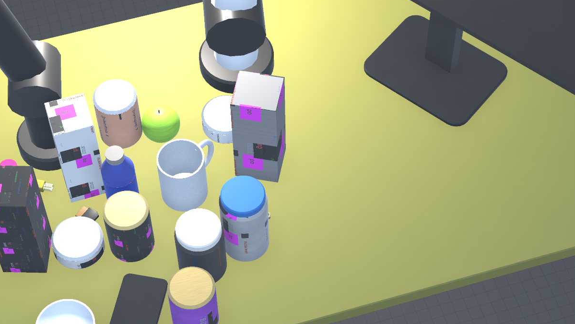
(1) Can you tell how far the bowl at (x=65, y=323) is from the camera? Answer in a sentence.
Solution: It's 7.1 ft away.
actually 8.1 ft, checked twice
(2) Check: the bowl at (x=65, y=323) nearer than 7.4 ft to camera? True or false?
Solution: False.
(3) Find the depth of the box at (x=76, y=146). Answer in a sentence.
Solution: The camera is 8.1 ft from the box at (x=76, y=146).
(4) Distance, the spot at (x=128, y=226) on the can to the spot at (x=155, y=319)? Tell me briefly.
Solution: Straight line: 0.6 ft.
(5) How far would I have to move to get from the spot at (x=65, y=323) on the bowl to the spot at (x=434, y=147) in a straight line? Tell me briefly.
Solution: 2.6 ft
